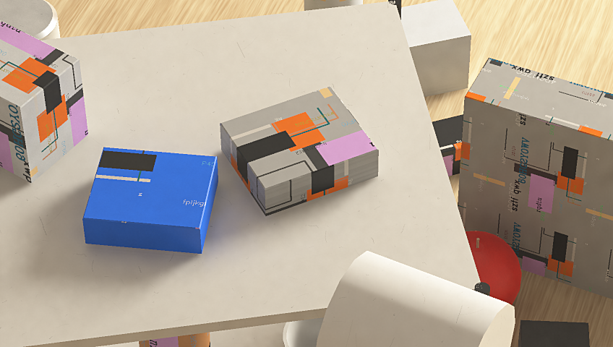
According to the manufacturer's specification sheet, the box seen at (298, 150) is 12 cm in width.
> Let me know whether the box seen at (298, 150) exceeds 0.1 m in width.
yes
